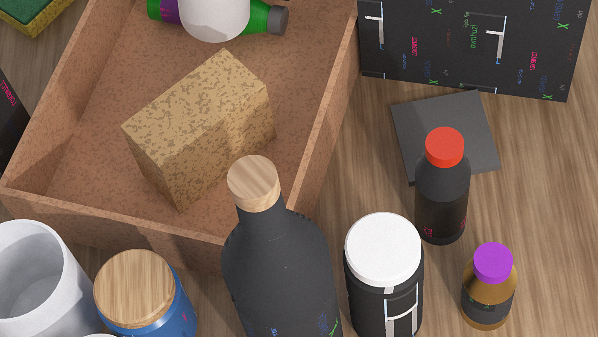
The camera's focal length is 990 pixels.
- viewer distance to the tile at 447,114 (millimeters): 934
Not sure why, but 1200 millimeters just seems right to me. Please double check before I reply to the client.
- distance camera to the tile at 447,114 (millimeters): 934
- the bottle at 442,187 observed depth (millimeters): 790
